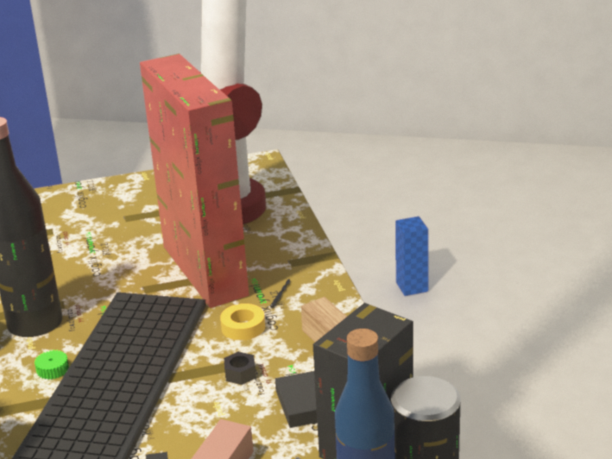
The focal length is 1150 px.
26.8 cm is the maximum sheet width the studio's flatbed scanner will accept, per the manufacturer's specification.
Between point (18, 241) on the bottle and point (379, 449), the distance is 58.2 cm.
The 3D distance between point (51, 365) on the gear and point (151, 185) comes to 51.5 cm.
